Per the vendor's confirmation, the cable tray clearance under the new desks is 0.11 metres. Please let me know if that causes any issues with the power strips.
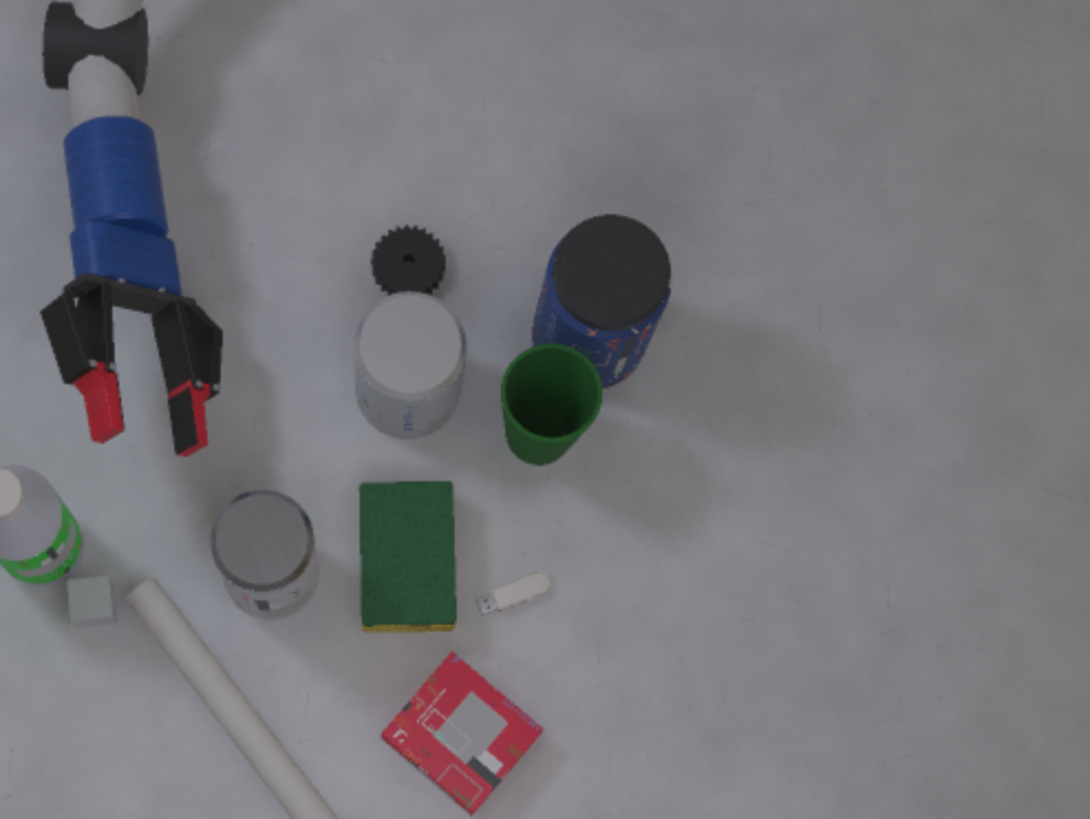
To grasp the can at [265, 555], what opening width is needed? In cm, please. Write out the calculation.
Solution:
Depth ≈ 124.6 cm
Edges: (220, 570), (314, 538)
Span in the image = sqrt((314 - 220)^2 + (570 - 538)^2) = 99 px
Focal length ≈ 1970 px
Physical span = depth * span in the image / focal length = 124.6 * 99 / 1970 = 6.3 cm
